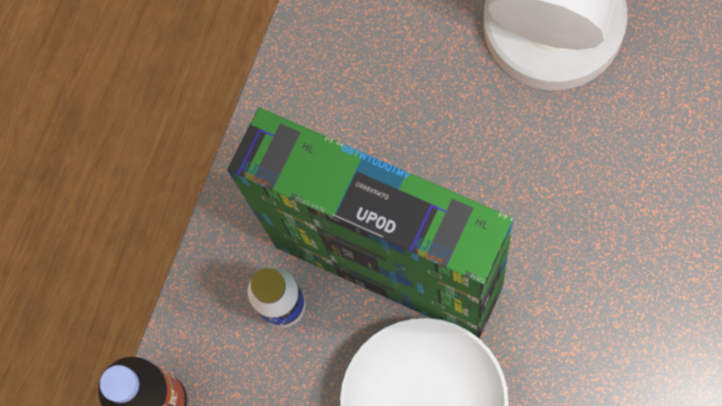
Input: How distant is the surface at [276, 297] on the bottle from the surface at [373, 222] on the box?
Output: ~21 centimeters
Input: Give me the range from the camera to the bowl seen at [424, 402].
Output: ~133 centimeters
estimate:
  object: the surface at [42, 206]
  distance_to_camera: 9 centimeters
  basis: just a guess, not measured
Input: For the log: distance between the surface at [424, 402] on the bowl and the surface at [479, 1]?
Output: ~40 centimeters
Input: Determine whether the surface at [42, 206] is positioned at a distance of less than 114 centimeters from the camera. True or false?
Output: false
